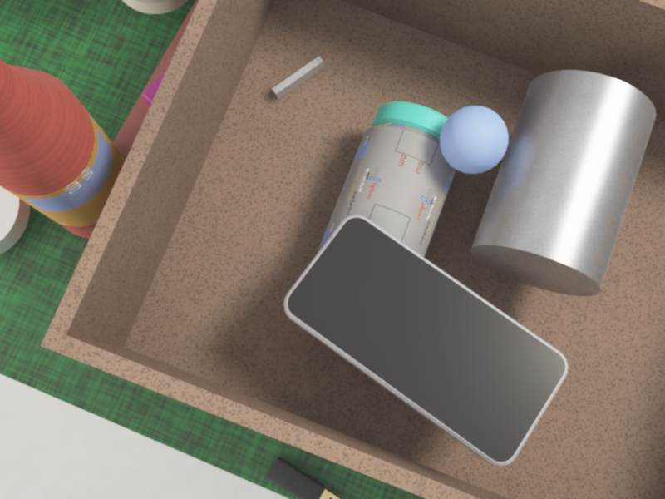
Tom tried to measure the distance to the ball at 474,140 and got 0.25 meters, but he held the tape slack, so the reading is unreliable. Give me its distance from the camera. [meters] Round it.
0.42 meters.
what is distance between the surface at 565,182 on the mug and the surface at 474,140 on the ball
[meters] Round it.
0.06 meters.
